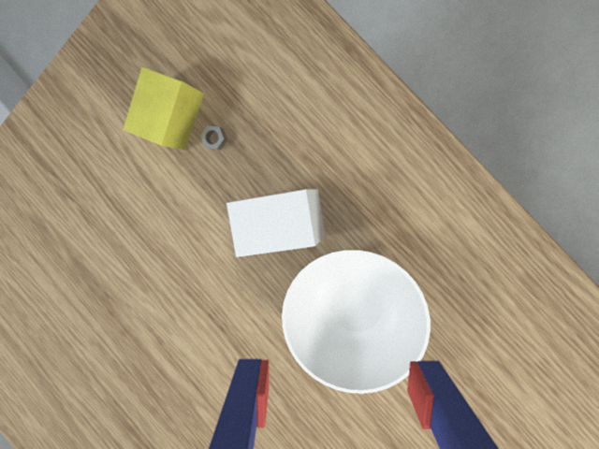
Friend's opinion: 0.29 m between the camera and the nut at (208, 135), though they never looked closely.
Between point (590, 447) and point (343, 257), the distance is 0.337 m.
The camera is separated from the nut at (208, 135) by 0.466 m.
